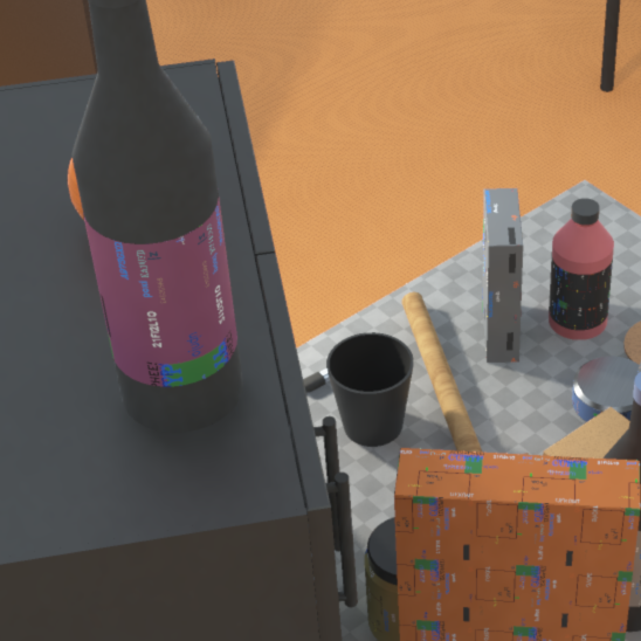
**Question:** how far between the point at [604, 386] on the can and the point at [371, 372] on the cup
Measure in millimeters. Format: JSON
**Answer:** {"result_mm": 249}

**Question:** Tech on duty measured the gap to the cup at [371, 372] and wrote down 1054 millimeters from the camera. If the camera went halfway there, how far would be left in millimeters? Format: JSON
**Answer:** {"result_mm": 527}

